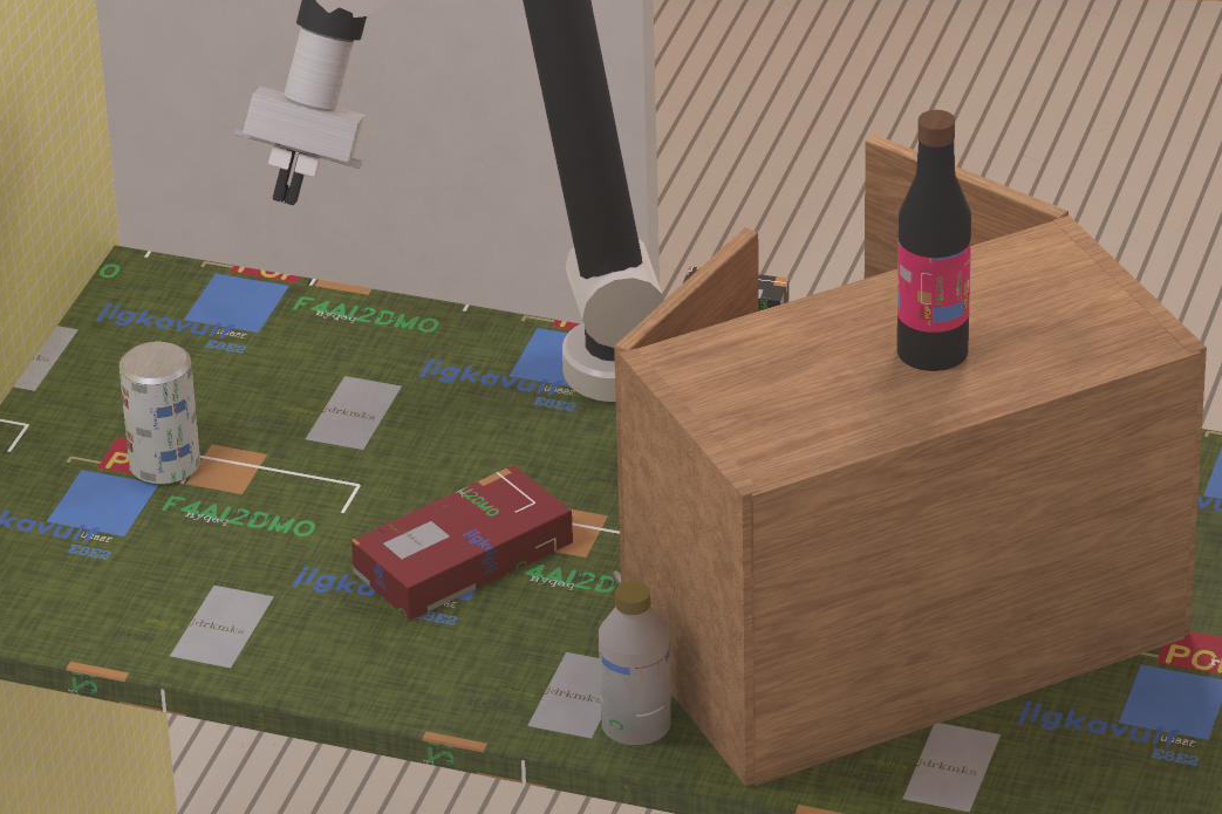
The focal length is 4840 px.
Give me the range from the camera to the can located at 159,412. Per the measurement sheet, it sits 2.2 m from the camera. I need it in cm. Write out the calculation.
Distance = 220.0 cm (from the question)
There's nothing to calculate: the depth is 220.0 cm.
